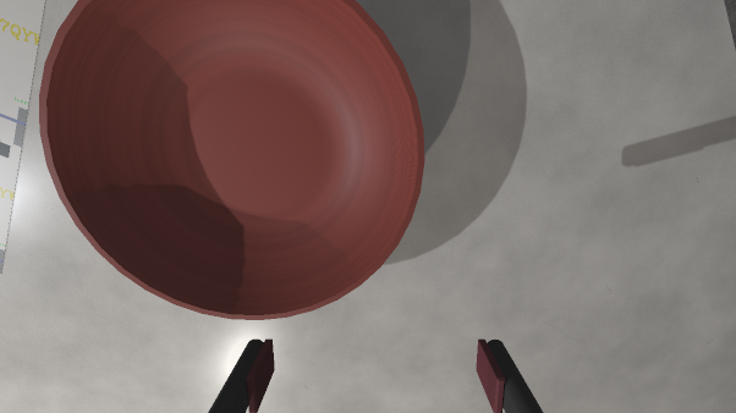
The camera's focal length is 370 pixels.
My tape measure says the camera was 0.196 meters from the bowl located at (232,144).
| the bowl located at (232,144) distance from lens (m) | 0.196 |
